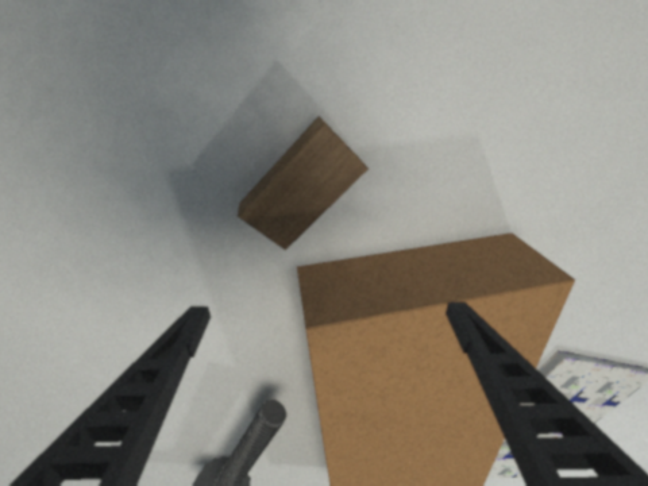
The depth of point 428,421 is 20.8 cm.
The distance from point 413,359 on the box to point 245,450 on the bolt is 14.9 cm.
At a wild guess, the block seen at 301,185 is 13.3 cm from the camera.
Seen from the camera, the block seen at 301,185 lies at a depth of 14.4 cm.
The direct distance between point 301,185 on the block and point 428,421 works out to 17.8 cm.
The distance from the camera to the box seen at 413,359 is 17 cm.
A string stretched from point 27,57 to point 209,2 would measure 7.1 cm.
